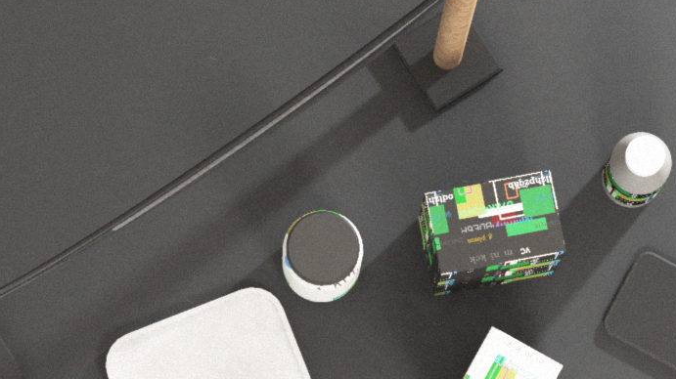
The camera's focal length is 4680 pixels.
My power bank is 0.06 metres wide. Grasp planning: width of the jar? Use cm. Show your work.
Depth ≈ 365.4 cm
Opposite edges: (283, 256), (361, 256)
Size in pixels = 361 − 283 = 78 px
Actual size = depth × size in pixels / focal length = 365.4 × 78 / 4680 = 6.1 cm
